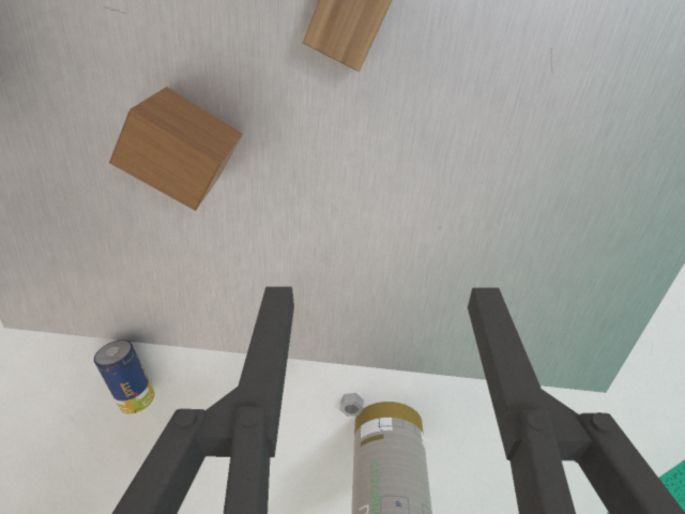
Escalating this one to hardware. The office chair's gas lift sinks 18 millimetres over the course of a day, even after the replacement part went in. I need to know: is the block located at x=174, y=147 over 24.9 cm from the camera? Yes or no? No
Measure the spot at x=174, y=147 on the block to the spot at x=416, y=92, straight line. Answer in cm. ~11.9 cm
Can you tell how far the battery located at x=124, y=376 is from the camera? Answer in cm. ~32 cm
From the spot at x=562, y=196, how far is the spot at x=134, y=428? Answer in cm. ~37.4 cm
